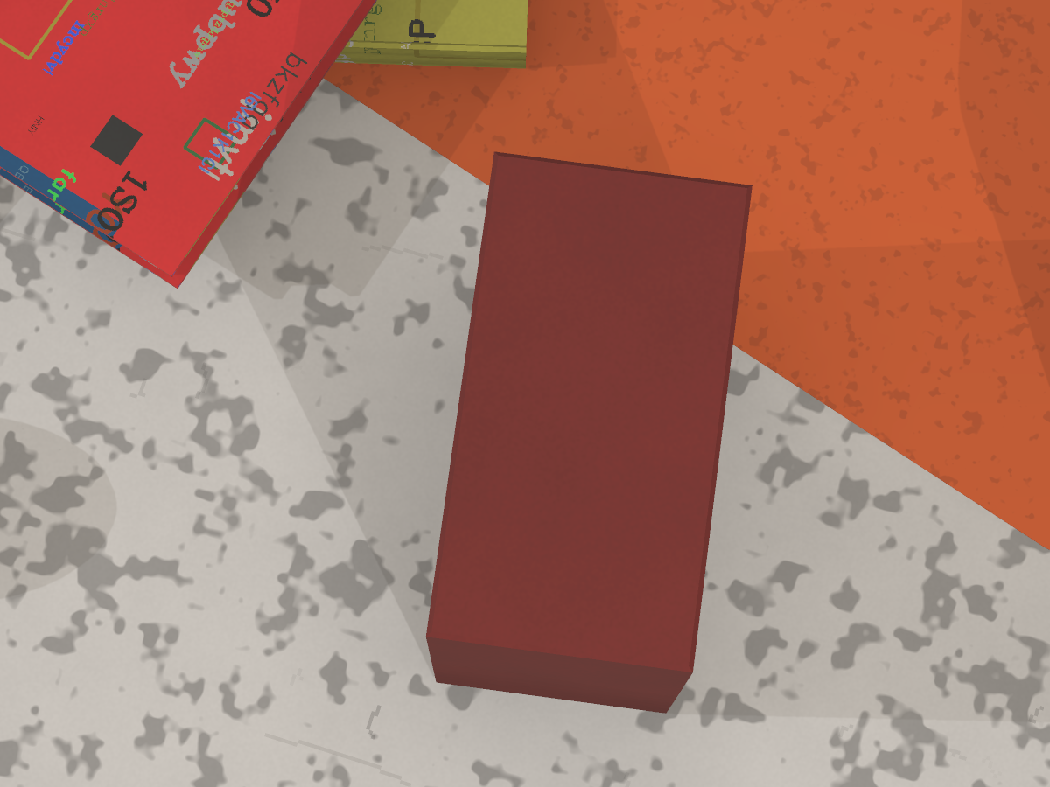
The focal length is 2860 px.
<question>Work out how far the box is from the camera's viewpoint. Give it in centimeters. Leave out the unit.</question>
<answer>44.5</answer>
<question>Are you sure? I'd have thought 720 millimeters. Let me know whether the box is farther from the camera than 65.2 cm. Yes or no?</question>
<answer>No</answer>
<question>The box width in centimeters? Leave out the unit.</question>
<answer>4.1</answer>
